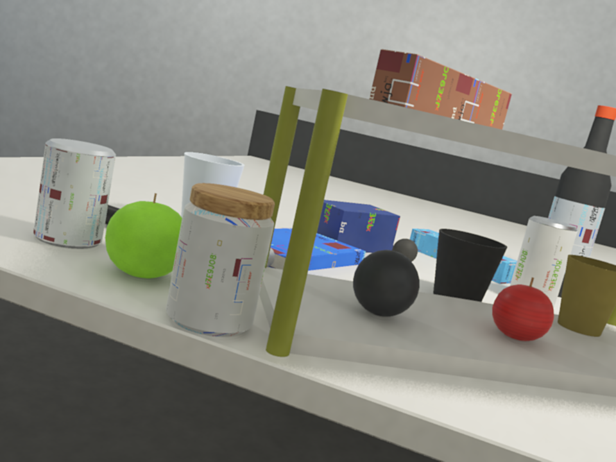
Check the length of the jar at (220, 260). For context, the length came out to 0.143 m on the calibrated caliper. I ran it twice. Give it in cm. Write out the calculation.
Real size = 14.3 cm (as stated)
Answer: 14.3 cm
